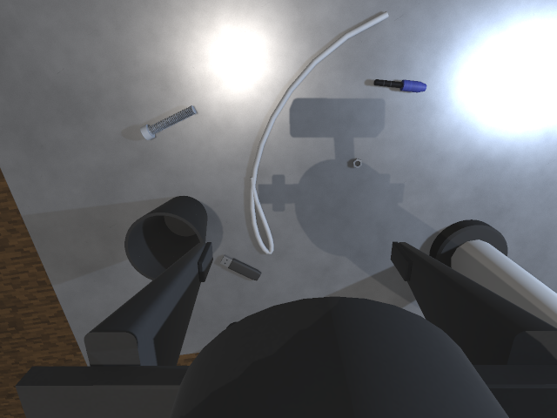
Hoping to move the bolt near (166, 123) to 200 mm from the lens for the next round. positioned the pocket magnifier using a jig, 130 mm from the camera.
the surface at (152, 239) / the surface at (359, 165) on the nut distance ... 248 mm
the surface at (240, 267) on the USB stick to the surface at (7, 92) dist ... 317 mm
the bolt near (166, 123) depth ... 364 mm
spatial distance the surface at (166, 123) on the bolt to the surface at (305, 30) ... 173 mm
